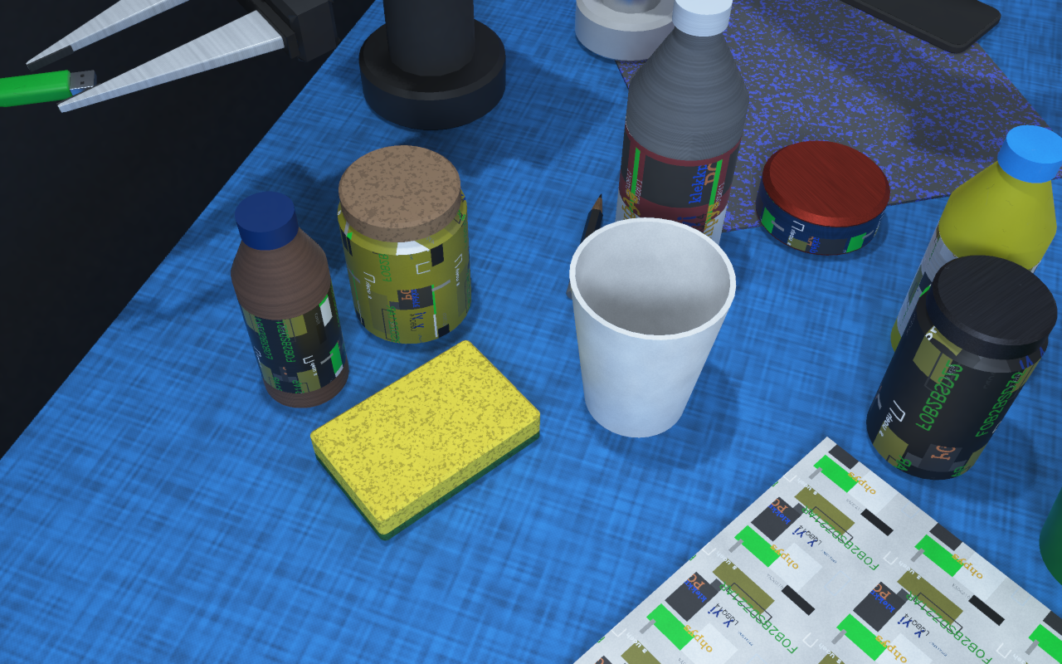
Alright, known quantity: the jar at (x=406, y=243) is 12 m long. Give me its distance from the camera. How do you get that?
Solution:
12 m can't be right, so I'll go by the picture.
Actual span ≈ 12.0 cm
Edge pixels: (398, 145), (409, 343)
Span in the image = sqrt((409 - 398)^2 + (343 - 145)^2) = 198 px
Focal length ≈ 1030 px
Depth = focal length * actual span / span in the image = 1030 * 12.0 / 198 = 62.4 cm
